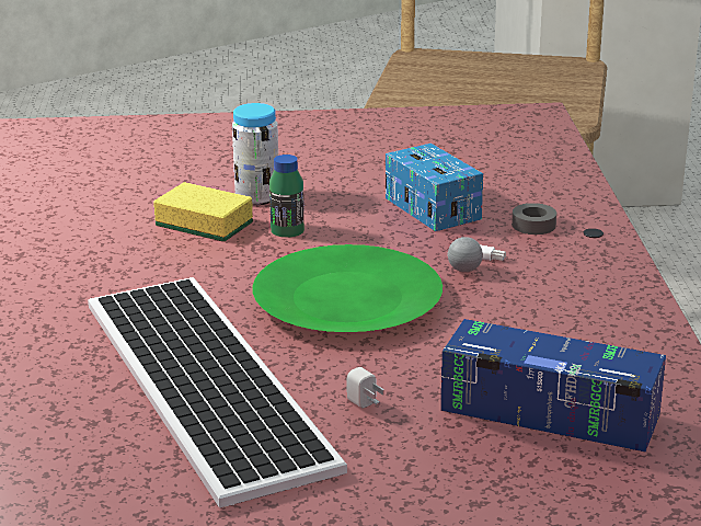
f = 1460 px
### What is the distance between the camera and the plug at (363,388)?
Somewhere near 4.9 ft.

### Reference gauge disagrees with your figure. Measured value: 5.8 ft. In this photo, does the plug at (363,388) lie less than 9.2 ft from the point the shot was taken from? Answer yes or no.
yes

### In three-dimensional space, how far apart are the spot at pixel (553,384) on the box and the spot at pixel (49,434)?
It comes to 2 ft.

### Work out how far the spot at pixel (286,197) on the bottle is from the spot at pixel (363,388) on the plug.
It comes to 1.6 ft.

